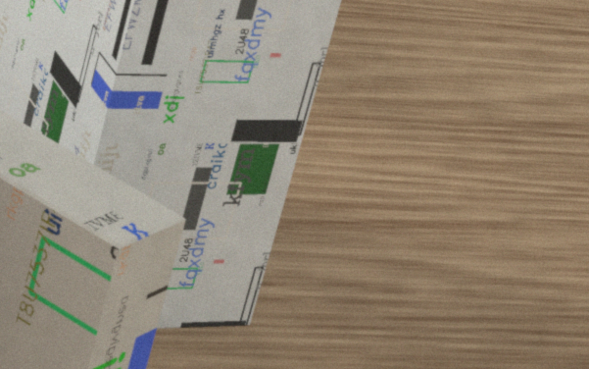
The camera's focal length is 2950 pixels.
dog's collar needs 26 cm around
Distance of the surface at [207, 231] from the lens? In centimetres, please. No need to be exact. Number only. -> 85
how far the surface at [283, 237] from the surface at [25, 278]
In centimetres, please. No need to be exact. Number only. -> 17
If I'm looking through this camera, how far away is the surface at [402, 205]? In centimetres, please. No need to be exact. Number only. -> 97
